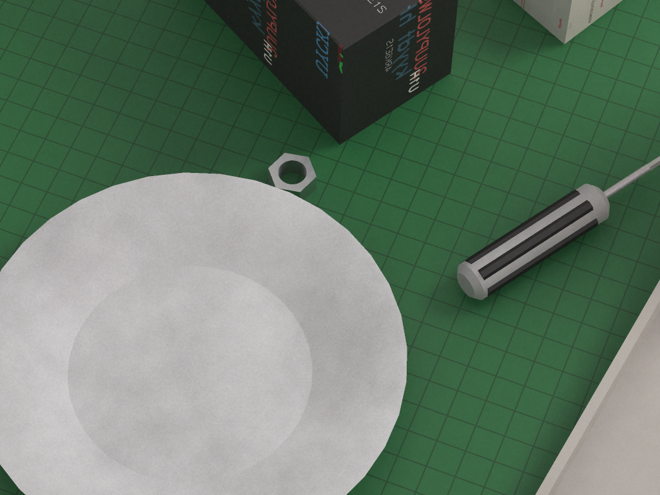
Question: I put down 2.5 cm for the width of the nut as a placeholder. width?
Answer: 2.1 cm

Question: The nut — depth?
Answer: 108.2 cm

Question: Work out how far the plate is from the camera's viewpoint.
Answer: 103.6 cm

